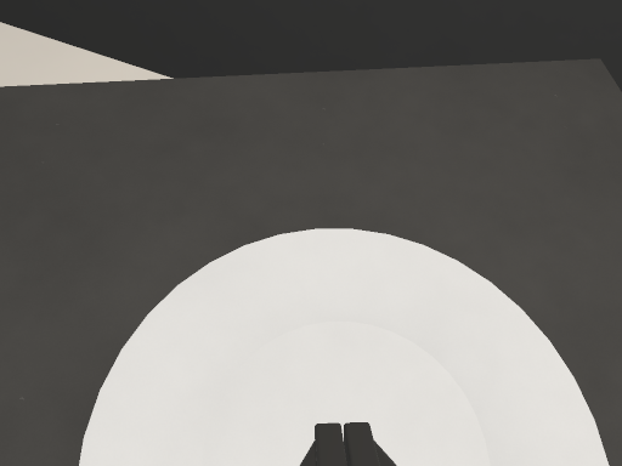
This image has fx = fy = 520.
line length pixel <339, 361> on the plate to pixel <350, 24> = 20.2 inches
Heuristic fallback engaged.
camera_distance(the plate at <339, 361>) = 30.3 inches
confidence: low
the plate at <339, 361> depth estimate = 10 inches
